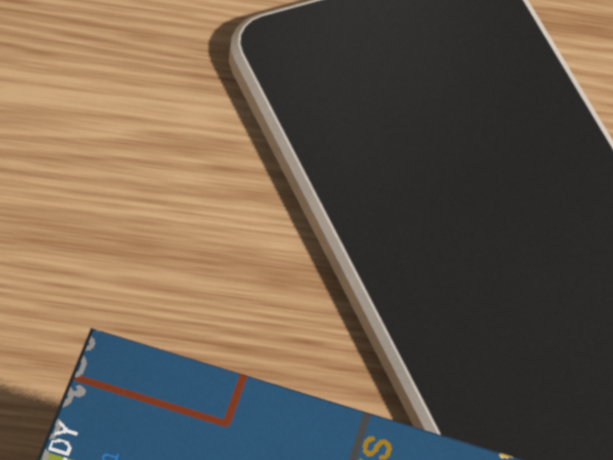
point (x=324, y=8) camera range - 50 cm
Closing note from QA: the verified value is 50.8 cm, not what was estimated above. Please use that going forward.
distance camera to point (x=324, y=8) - 50.8 cm
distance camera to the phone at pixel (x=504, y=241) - 47.8 cm
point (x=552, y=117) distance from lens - 49.8 cm
